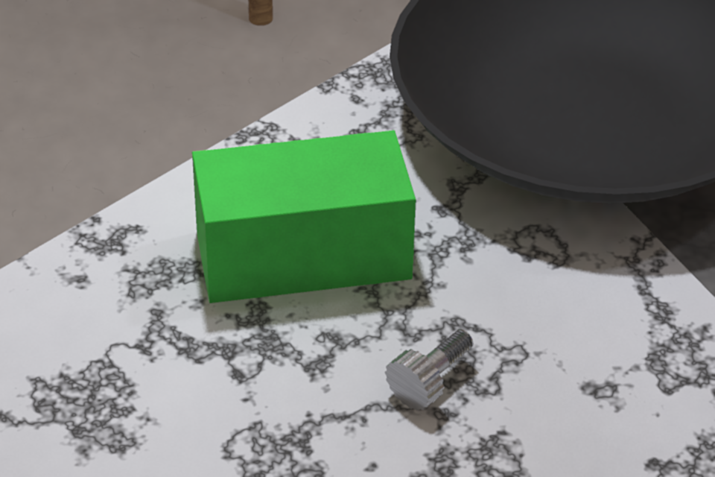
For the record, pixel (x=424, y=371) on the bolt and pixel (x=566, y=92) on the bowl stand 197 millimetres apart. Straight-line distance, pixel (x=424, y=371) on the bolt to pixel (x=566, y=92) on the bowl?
197 millimetres
